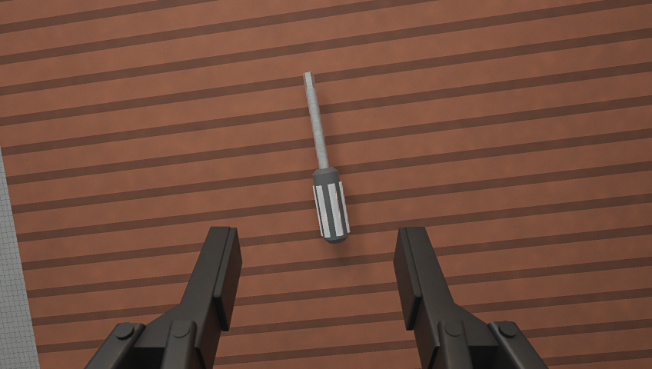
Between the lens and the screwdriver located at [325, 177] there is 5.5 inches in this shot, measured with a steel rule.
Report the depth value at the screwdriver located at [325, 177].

5.5 inches

